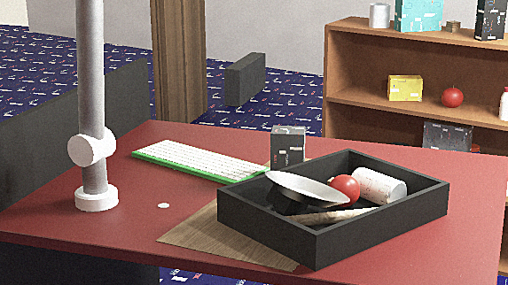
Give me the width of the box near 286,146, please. 0.08 m.
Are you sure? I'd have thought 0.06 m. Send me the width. 0.08 m.
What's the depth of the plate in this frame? 1.67 m.
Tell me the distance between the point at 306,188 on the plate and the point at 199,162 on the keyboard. 0.39 m.
